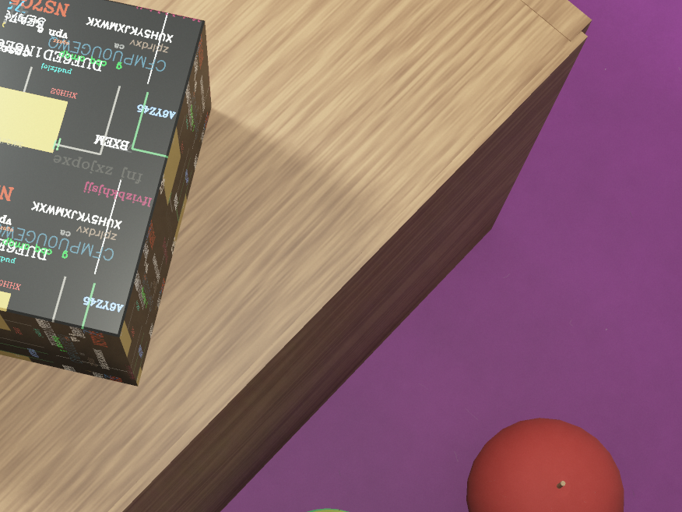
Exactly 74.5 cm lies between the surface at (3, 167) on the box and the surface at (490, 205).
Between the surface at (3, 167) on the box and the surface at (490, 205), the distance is 74.5 cm.
